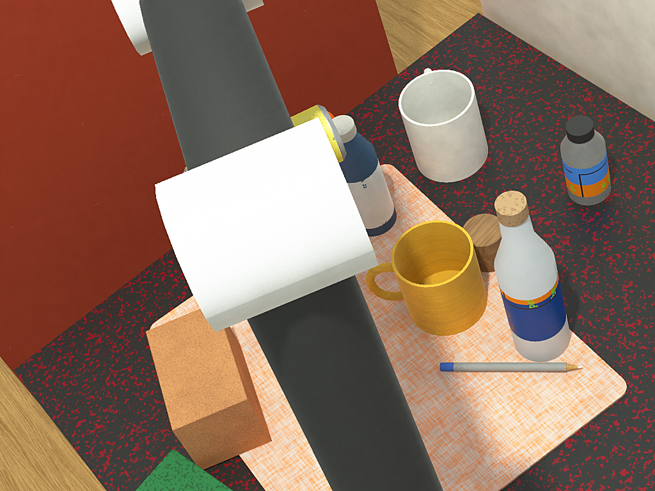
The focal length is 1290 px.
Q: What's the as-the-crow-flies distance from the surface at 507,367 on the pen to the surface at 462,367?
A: 4.8 cm
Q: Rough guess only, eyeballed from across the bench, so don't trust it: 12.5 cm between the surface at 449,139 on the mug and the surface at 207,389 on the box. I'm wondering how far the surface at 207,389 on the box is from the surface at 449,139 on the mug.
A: 40.8 cm
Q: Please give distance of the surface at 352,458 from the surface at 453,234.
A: 63.7 cm
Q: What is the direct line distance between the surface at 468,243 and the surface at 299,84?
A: 69 cm
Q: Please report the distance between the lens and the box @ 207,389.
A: 134.1 cm
